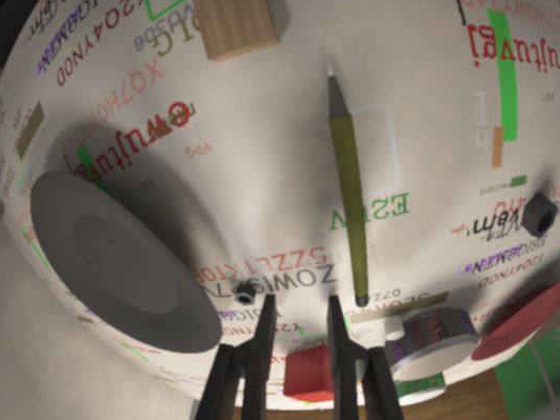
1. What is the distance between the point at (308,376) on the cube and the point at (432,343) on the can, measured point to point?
~0.103 m
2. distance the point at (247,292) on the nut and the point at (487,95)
~0.167 m
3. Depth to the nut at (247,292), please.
~0.134 m
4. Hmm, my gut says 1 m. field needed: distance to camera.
~0.134 m
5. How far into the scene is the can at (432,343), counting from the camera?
~0.116 m
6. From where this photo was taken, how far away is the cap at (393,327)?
~0.137 m
